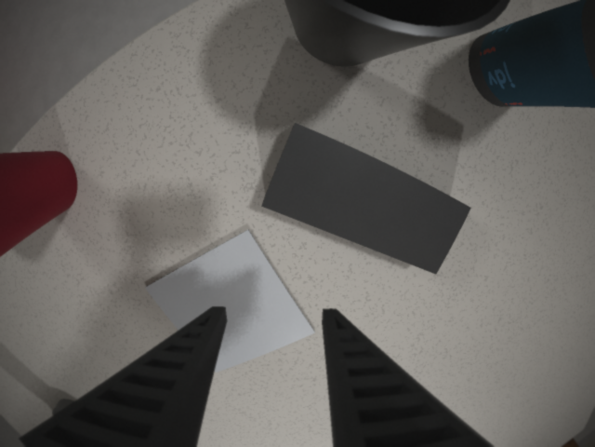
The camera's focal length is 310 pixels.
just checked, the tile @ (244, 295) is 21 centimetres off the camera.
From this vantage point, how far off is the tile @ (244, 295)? The stated value is 21 centimetres.
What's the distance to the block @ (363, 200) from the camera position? 16.5 centimetres from the camera.
